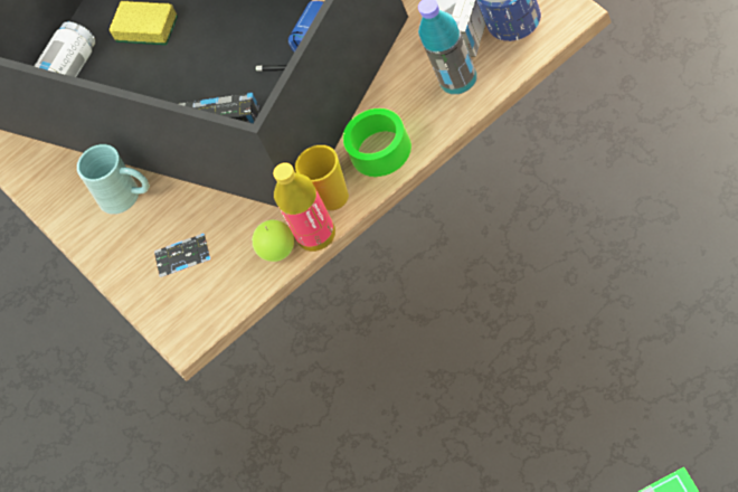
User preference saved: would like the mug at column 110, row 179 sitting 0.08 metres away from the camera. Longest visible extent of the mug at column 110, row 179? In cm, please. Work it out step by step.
Distance ≈ 419.4 cm
Edges: (83, 153), (133, 203)
Size in the image = √((133 − 83)² + (203 − 153)²) = 71 px
Focal length ≈ 2620 px
Real size = distance × size in the image ÷ focal length = 419.4 × 71 ÷ 2620 = 11.4 cm
